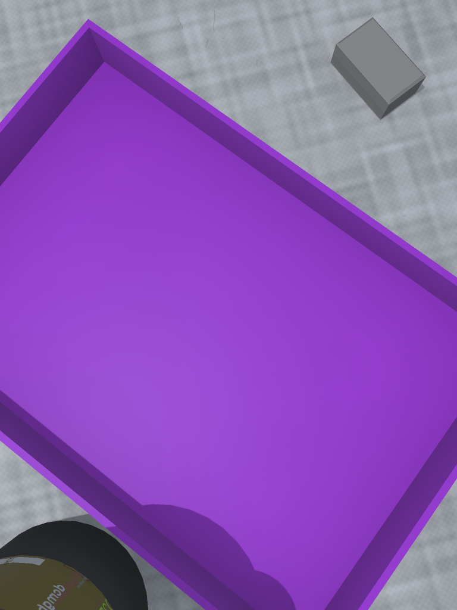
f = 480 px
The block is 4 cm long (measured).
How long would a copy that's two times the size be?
It works out to 8 cm.

